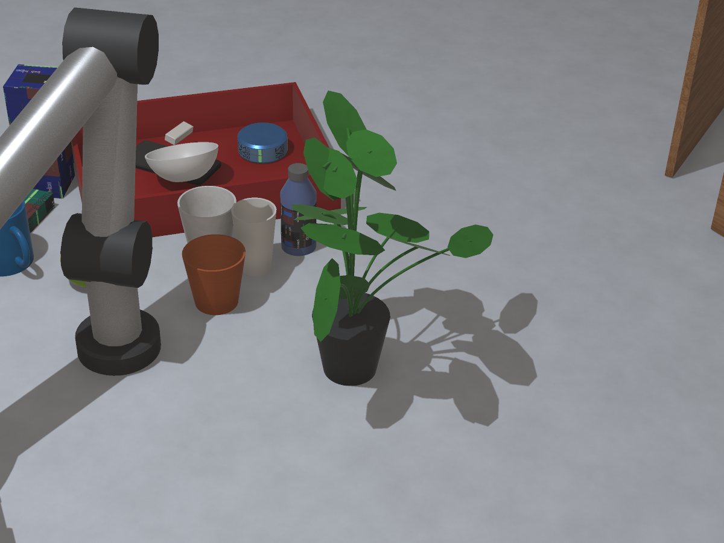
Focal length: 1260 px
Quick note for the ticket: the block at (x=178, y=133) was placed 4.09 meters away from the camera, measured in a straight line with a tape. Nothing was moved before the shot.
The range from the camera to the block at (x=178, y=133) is 4.09 meters.
